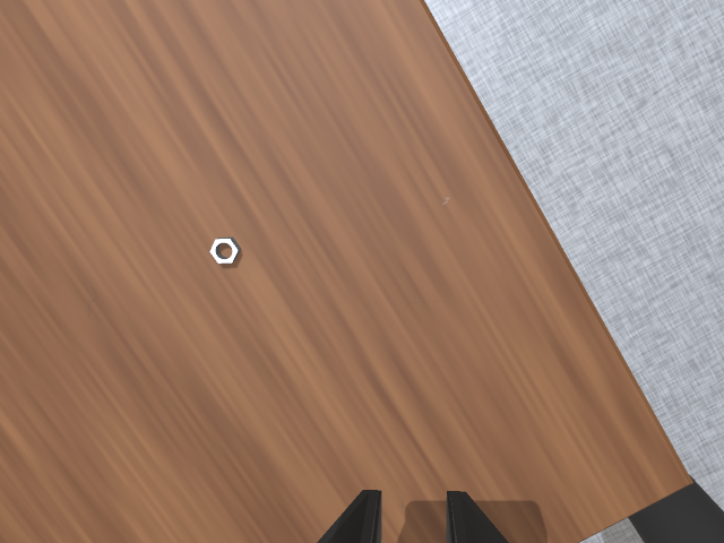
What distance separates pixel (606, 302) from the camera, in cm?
Roughly 93.9 cm
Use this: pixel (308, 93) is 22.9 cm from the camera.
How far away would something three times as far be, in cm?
68.7 cm
